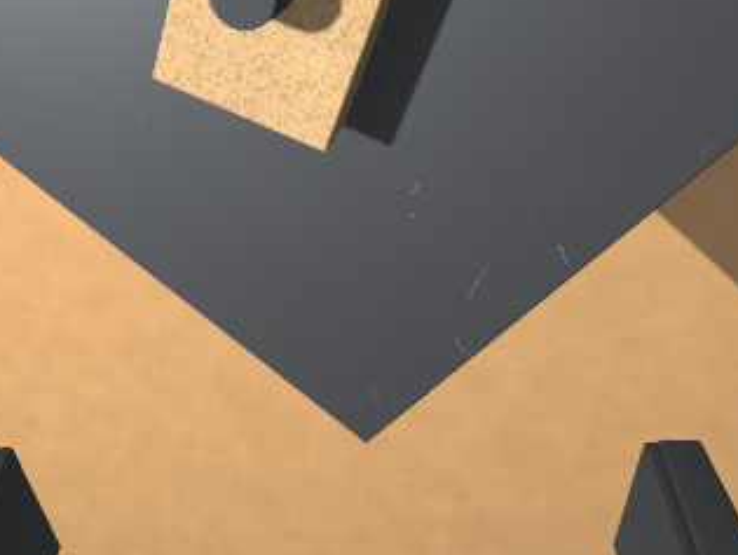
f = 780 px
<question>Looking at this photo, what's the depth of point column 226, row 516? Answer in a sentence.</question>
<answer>The z-distance from the camera to point column 226, row 516 is 163.5 centimeters.</answer>
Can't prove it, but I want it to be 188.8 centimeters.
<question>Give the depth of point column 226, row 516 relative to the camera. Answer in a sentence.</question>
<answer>The range from the camera to point column 226, row 516 is 163.5 centimeters.</answer>
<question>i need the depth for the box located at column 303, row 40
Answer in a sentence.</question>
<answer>In camera coordinates, the box located at column 303, row 40 has a depth of 35.5 centimeters.</answer>
